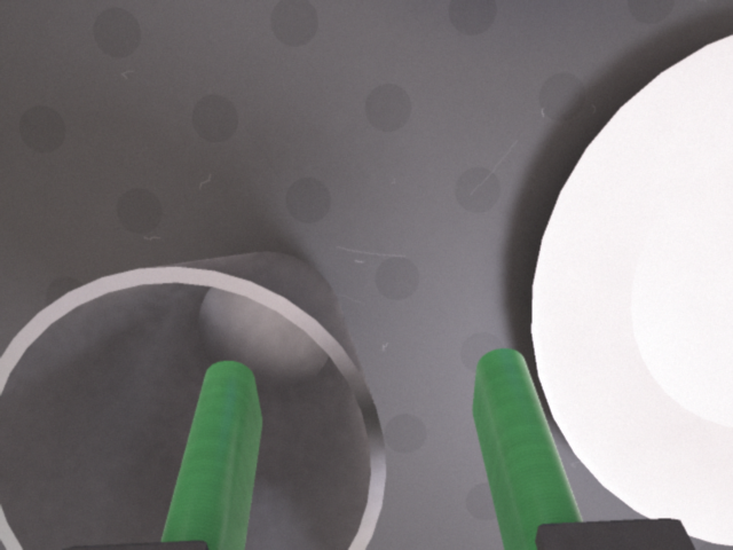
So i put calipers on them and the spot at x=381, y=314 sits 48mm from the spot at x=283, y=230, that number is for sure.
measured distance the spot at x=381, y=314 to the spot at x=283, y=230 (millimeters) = 48
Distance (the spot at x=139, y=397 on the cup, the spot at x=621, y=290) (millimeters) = 167
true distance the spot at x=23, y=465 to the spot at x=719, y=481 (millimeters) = 230
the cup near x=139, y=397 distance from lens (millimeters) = 176
